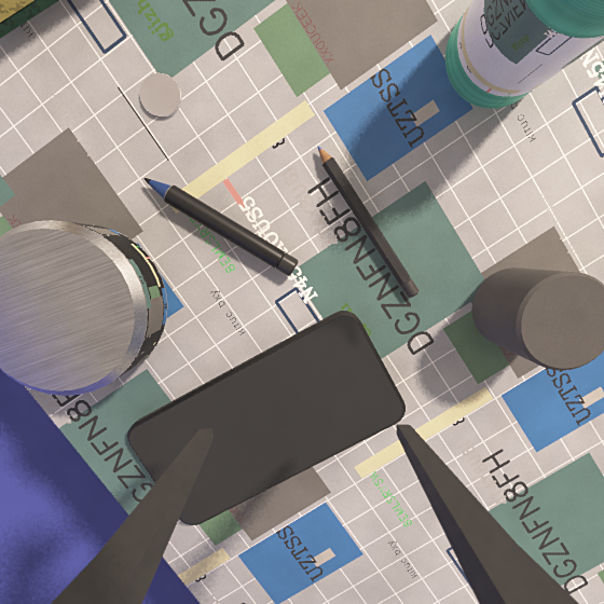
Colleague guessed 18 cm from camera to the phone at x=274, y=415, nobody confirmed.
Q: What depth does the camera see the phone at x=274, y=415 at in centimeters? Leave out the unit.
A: 20.4
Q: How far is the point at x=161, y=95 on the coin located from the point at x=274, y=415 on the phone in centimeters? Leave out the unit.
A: 18.1
